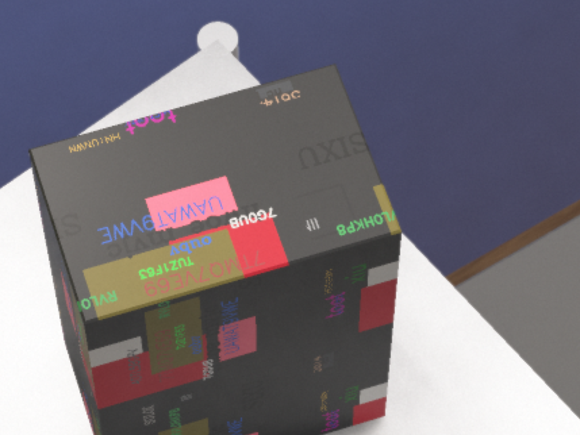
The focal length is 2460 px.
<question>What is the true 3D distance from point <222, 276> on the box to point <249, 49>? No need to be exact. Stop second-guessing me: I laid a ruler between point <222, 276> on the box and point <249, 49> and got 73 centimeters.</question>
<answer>73 centimeters</answer>
